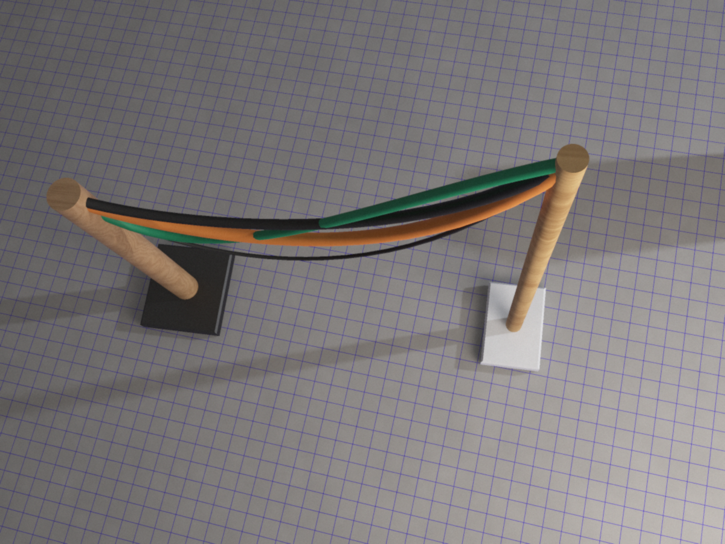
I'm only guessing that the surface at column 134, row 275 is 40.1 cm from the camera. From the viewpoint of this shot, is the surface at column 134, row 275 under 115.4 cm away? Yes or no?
yes
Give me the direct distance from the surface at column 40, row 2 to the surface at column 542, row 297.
75 cm
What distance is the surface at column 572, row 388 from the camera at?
77.1 cm
